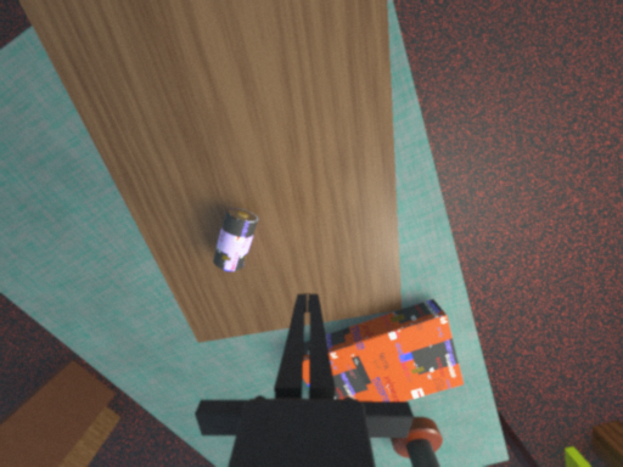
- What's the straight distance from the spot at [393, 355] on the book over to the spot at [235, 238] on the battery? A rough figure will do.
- The direct distance between the spot at [393, 355] on the book and the spot at [235, 238] on the battery works out to 25 centimetres.
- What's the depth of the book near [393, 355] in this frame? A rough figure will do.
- The distance from the camera to the book near [393, 355] is 29 centimetres.
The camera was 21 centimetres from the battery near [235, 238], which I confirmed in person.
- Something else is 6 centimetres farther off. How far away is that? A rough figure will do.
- That would be 27 centimetres.
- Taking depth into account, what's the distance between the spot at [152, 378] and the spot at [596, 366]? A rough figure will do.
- Taking depth into account, the spot at [152, 378] and the spot at [596, 366] are 248 centimetres apart.
